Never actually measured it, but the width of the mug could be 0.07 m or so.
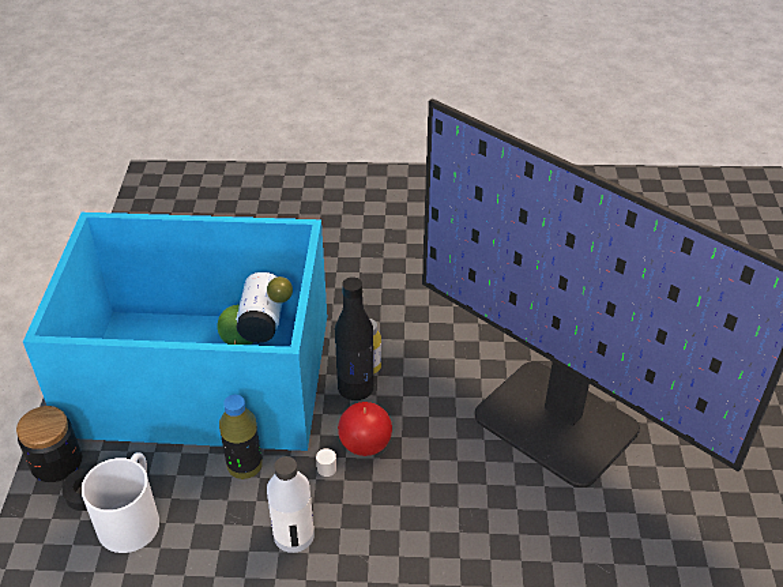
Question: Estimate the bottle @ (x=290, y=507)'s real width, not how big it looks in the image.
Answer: I'd put it at 0.06 m.

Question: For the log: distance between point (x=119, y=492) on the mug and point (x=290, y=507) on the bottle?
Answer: 0.29 m or so.

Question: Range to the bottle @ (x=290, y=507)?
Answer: 1.31 m.

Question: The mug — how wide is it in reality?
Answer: Maybe 0.09 m.

